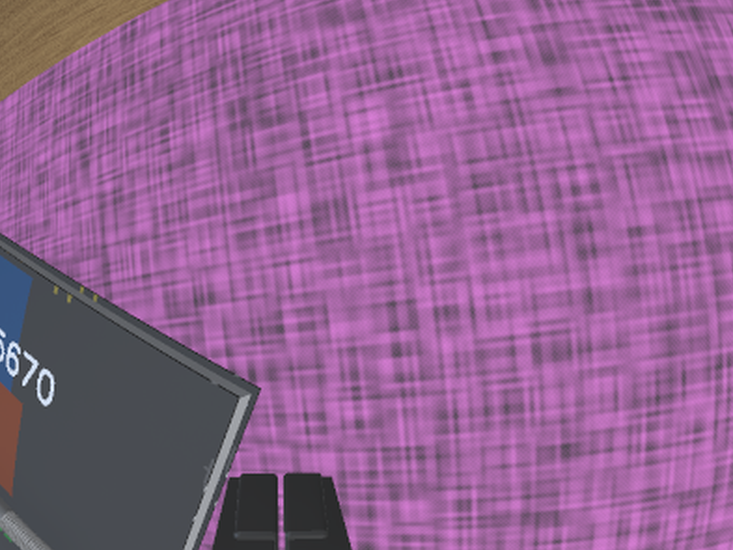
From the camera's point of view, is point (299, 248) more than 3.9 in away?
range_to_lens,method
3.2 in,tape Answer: No
